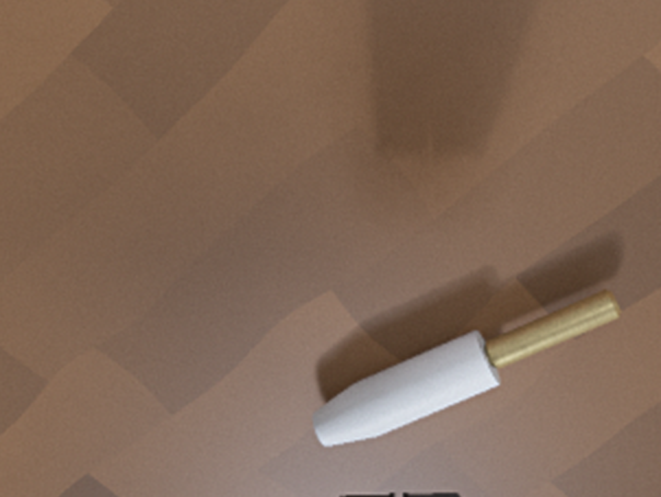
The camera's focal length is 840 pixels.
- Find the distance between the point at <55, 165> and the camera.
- 0.108 meters
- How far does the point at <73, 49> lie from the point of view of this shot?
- 0.102 meters
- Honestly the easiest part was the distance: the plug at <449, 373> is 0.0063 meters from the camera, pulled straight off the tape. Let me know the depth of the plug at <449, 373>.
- About 0.107 meters, going by the photo. Is 0.0063 meters a typo?
